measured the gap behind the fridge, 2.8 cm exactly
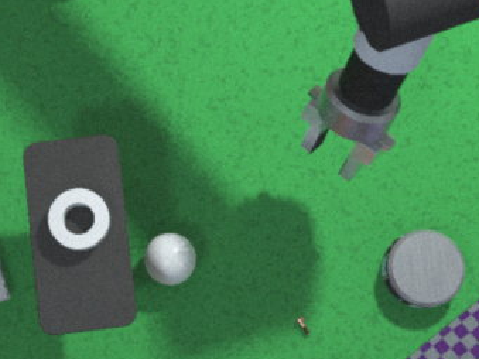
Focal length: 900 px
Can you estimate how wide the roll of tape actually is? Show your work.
Distance from the camera: about 87.7 cm
Edges: (48, 219), (109, 219)
Size in the image = 109 - 48 = 61 px
Actual size = distance from the camera * size in the image / focal length = 87.7 * 61 / 900 = 5.9 cm
